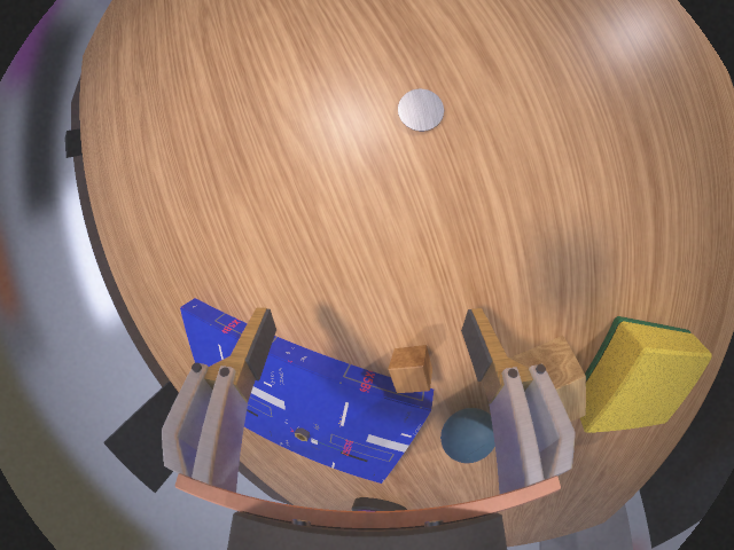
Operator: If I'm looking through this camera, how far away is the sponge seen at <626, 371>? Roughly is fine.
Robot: 0.09 m
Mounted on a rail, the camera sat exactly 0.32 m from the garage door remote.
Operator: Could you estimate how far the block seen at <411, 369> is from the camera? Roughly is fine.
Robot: 0.14 m
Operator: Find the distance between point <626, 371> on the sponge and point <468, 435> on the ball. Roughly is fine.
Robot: 0.11 m
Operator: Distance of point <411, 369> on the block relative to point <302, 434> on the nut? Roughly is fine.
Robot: 0.14 m
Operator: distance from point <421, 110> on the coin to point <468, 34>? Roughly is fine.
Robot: 0.05 m
